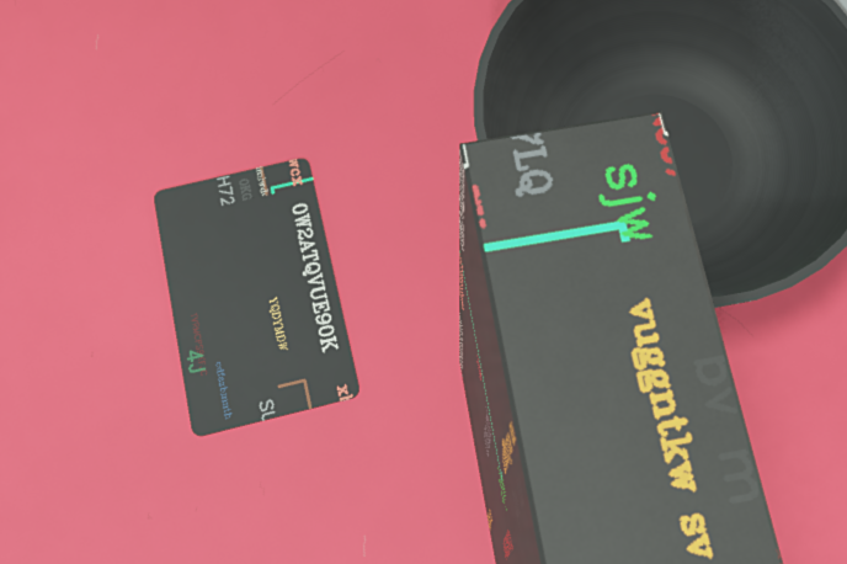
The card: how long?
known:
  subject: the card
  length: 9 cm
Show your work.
Physical span = 9.0 cm (as stated)
No estimate is needed, so the answer is 9.0 cm.
